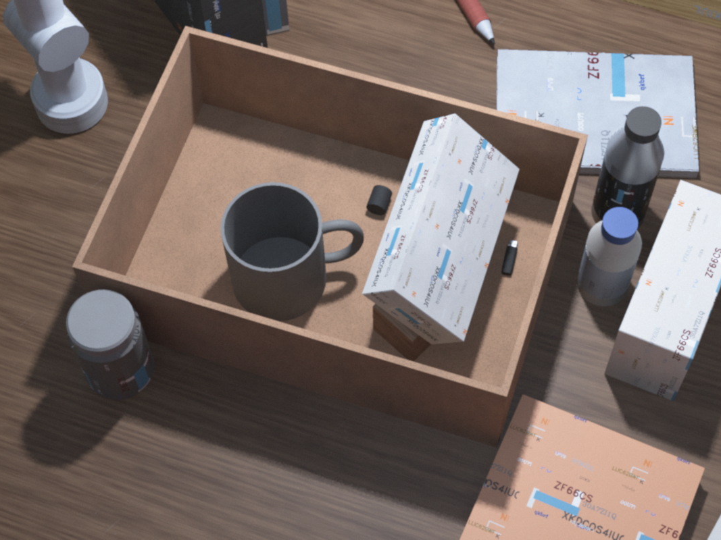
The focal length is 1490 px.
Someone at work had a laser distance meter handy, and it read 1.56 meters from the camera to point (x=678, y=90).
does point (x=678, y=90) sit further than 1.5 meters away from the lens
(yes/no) yes
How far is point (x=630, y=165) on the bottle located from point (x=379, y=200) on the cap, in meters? 0.26 meters
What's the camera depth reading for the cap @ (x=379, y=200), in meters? 1.5 meters
